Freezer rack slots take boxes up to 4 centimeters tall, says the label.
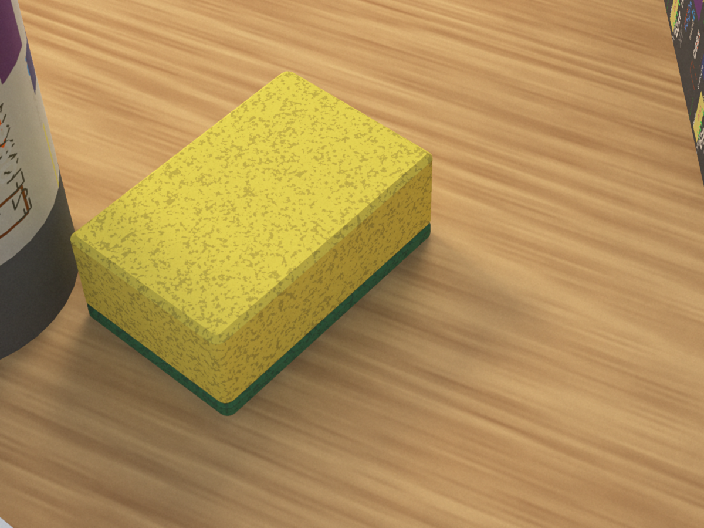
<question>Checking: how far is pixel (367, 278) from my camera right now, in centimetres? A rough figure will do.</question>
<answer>The distance from the camera to pixel (367, 278) is 48 centimeters.</answer>
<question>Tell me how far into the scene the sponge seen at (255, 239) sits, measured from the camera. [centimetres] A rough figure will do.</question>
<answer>The sponge seen at (255, 239) has a depth from the camera of 45 centimeters.</answer>
